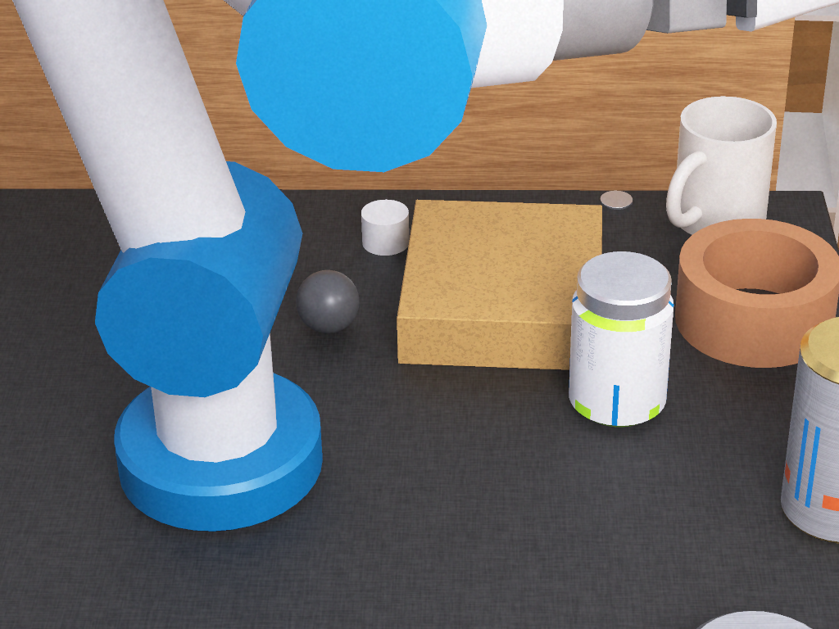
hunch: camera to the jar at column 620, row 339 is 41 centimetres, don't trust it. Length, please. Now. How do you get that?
Distance from the camera ≈ 116.1 cm
Opposite edges: (617, 426), (624, 251)
Span in the image = √((624 − 617)² + (426 − 251)²) = 175 px
Focal length ≈ 1860 px
True span = distance from the camera × span in the image / focal length = 116.1 × 175 / 1860 = 10.9 cm
